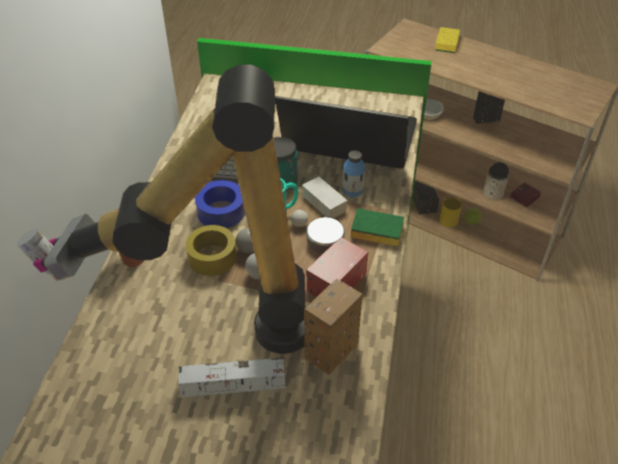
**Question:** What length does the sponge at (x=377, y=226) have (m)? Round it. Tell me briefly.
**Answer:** 0.1 metres end to end.

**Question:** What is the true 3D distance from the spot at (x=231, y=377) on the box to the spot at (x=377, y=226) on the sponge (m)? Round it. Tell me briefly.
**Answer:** About 0.5 metres, straight-line.

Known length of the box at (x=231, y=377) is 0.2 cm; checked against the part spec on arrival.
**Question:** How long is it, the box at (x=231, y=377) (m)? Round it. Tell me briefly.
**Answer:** About 0.2 metres, going by the photo. Is 0.2 cm a typo?

